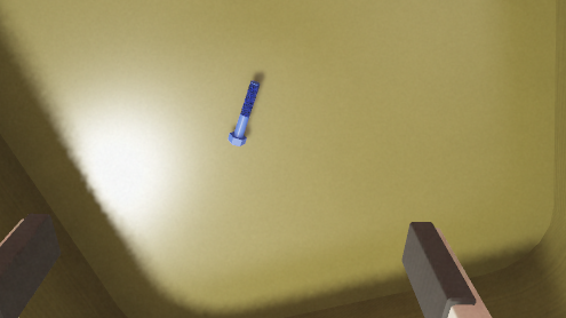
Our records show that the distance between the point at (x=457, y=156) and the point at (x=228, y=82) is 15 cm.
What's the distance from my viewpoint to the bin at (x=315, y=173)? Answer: 27.4 cm
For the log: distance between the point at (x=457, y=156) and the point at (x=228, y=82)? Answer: 15 cm
